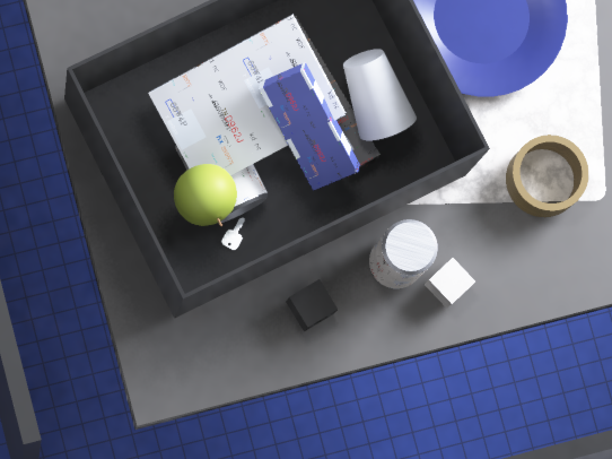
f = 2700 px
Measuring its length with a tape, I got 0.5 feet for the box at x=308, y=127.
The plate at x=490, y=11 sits 11.3 feet from the camera.
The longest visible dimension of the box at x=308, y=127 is 0.5 feet.
